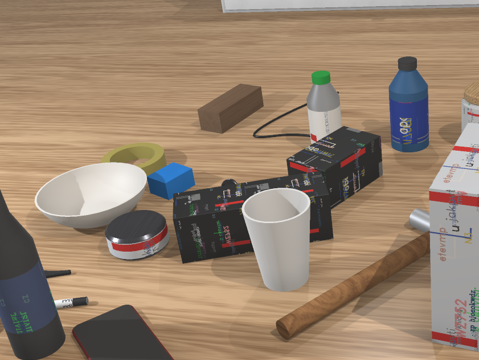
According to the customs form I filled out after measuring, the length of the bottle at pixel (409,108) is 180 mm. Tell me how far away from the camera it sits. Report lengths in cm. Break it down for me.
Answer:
True span ≈ 18.0 cm (as stated)
Edges: (407, 56), (410, 151)
Span in the image = √((410 - 407)² + (151 - 56)²) = 95 px
Focal length ≈ 750 px
Distance from the camera = focal length × true span / span in the image = 750 × 18.0 / 95 = 142.1 cm
